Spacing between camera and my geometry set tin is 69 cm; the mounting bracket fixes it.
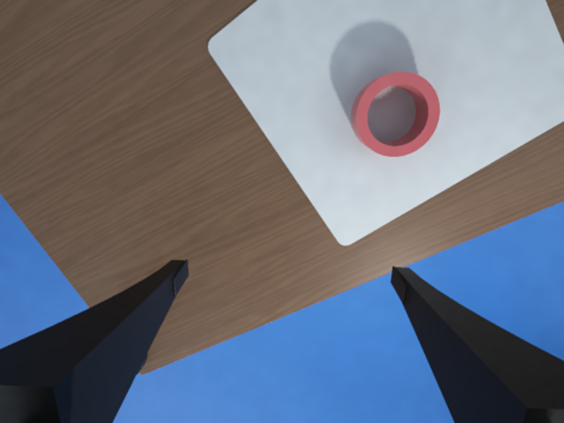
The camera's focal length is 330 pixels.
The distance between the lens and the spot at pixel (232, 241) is 54.2 cm.
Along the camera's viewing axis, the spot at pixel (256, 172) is 50.5 cm out.
